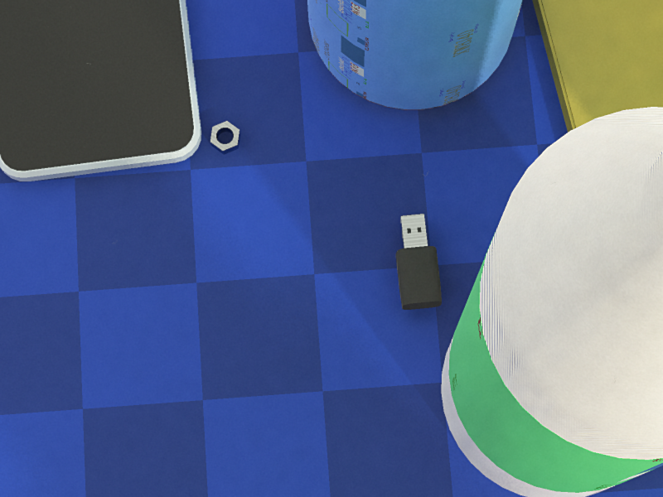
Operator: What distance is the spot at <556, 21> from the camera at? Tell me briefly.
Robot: 52.9 centimeters from the camera.
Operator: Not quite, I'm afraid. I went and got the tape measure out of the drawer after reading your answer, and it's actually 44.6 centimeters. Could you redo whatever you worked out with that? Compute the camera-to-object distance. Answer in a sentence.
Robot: It's 44.6 centimeters away.
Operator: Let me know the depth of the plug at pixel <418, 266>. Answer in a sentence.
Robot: It's 42.8 centimeters away.
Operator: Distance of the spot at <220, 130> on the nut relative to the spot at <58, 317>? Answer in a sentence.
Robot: It comes to 7.3 centimeters.
